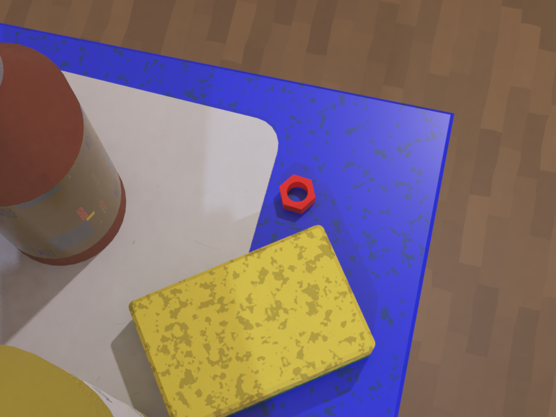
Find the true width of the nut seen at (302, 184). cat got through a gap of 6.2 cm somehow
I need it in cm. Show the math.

Depth ≈ 47.4 cm
Edges: (281, 197), (313, 190)
Size in the image = √((313 − 281)² + (197 − 190)²) = 33 px
Focal length ≈ 970 px
True size = depth × size in the image ÷ focal length = 47.4 × 33 ÷ 970 = 1.6 cm
